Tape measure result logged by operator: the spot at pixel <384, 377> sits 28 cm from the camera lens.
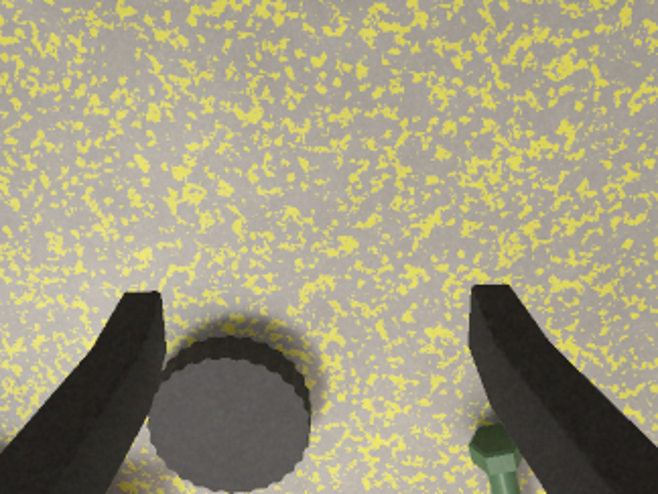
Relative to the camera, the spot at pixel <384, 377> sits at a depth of 28 cm.
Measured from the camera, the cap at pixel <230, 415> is 27 cm away.
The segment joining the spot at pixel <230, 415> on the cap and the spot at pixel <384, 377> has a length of 5.3 cm.
